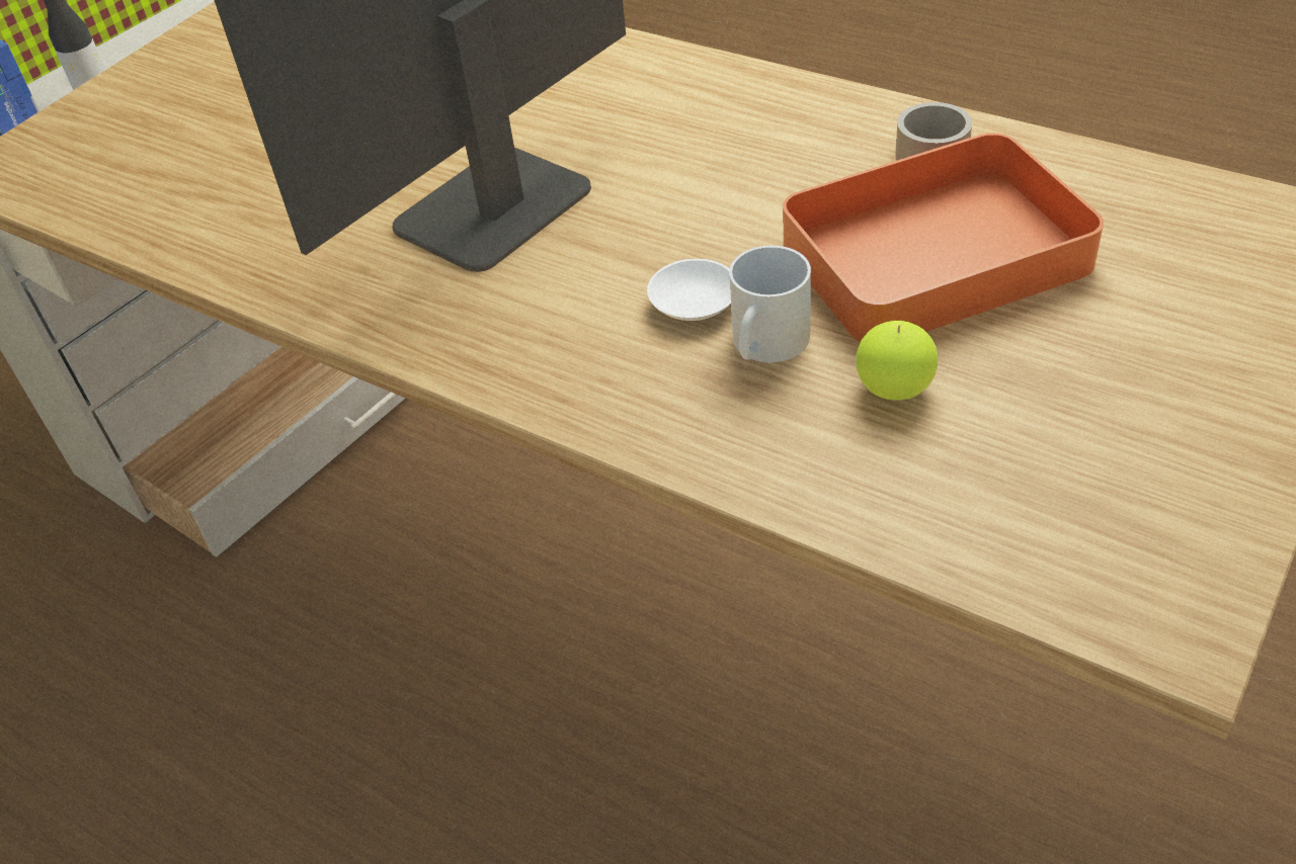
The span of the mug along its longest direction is 0.13 m.
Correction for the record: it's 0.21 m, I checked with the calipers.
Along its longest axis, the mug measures 0.21 m.
